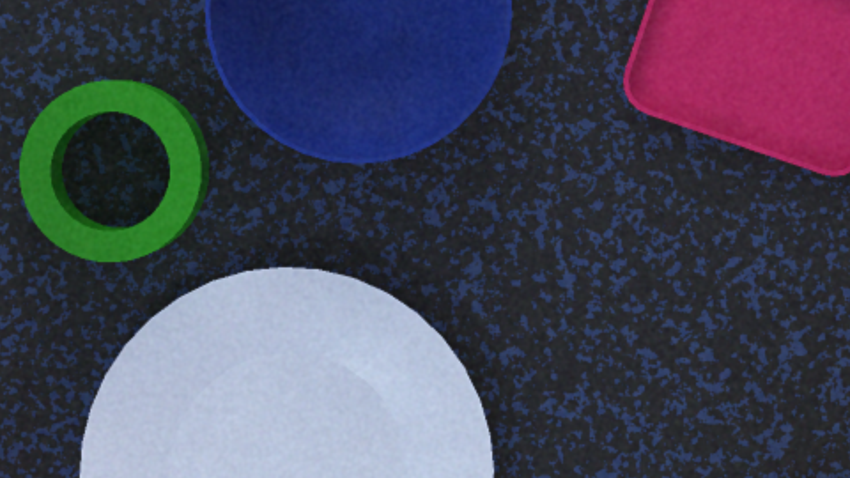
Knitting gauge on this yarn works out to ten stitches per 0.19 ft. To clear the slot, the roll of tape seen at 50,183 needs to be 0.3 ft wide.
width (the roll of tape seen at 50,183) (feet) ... 0.4
